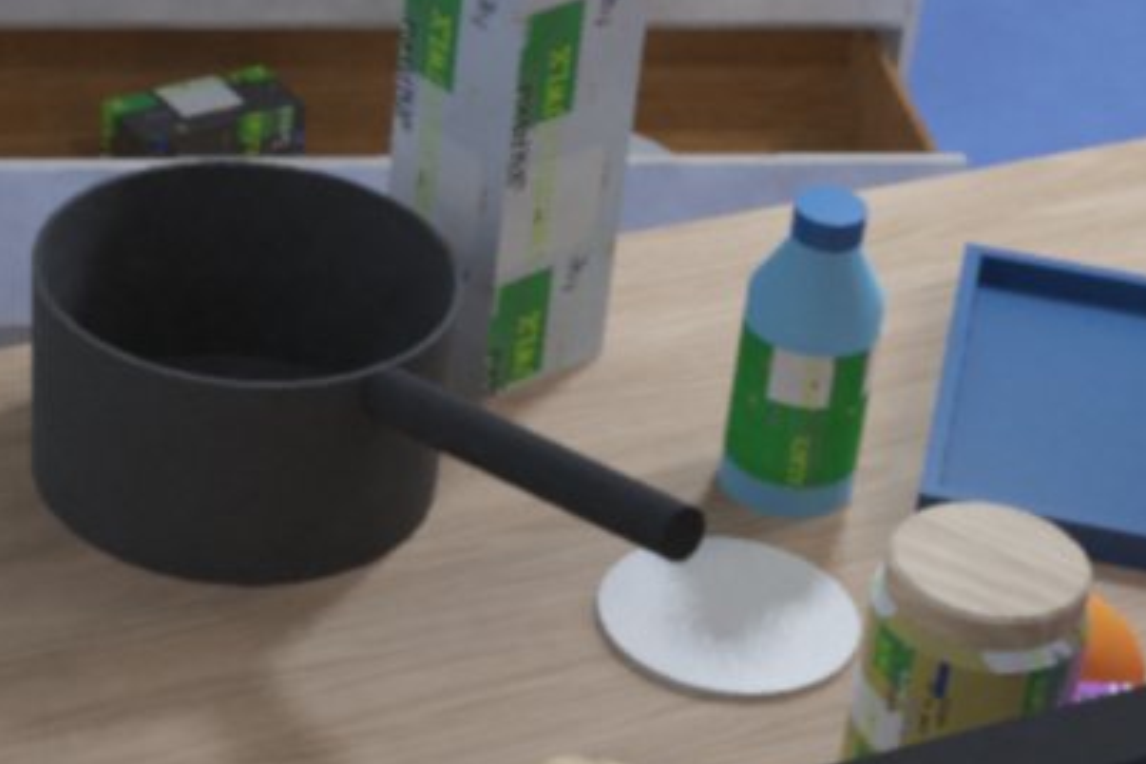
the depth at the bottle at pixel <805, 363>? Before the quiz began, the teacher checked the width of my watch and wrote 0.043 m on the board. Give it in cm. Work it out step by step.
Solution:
True size: about 5.5 cm
Endpoints: (738, 340), (873, 363)
Apparent size = sqrt((873 - 738)^2 + (363 - 340)^2) = 137 px
Focal length: about 4090 px
Distance = focal length * true size / apparent size = 4090 * 5.5 / 137 = 164.2 cm
